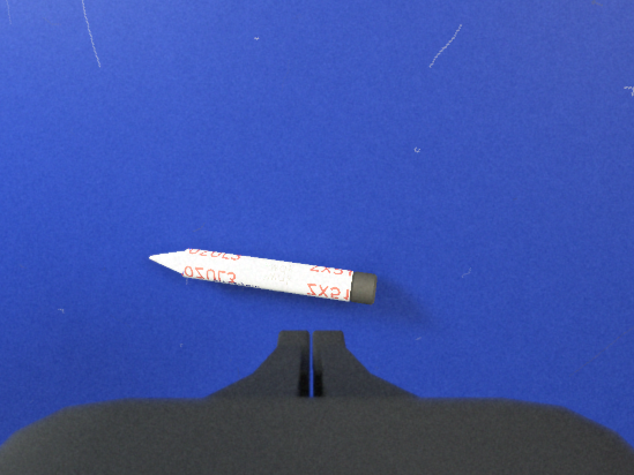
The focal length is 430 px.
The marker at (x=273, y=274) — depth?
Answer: 17.8 cm
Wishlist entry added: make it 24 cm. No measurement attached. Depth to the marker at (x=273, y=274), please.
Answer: 17.8 cm
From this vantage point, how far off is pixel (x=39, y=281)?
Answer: 21.8 cm
